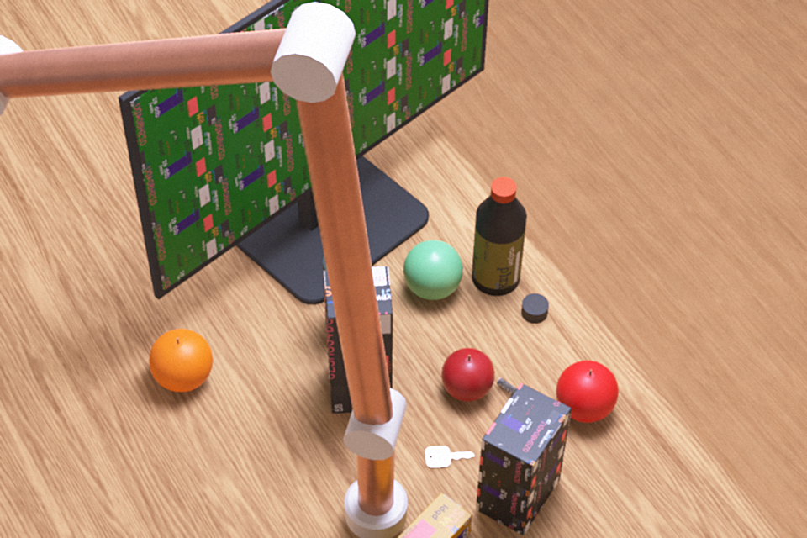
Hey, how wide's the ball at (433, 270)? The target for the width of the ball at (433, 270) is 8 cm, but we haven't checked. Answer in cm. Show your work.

Distance from the camera ~ 203.9 cm
Edge pixels: (403, 269), (462, 269)
Apparent span = 462 - 403 = 59 px
Focal length ~ 1660 px
Real span = distance from the camera * apparent span / focal length = 203.9 * 59 / 1660 = 7.2 cm
